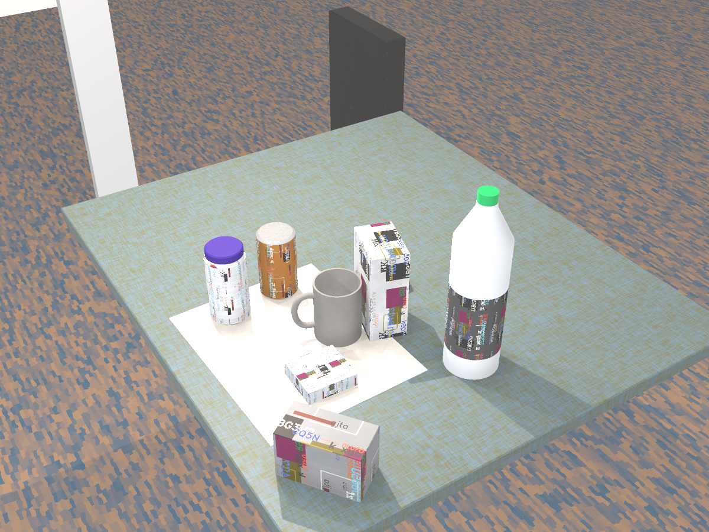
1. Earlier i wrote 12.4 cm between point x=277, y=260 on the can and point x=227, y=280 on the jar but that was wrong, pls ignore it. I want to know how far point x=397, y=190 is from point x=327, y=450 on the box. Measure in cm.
~79.7 cm
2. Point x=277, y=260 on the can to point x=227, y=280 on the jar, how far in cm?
~10.2 cm
